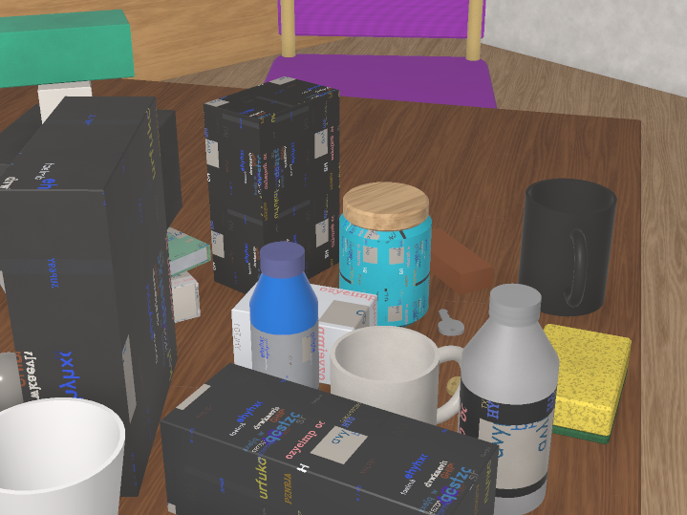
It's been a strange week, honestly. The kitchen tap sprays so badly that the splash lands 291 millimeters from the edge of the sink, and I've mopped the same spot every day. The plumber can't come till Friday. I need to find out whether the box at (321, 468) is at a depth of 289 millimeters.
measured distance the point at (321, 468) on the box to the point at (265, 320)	146 millimeters.
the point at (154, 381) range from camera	724 millimeters.
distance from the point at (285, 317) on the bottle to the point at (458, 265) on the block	263 millimeters.
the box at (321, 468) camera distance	585 millimeters.
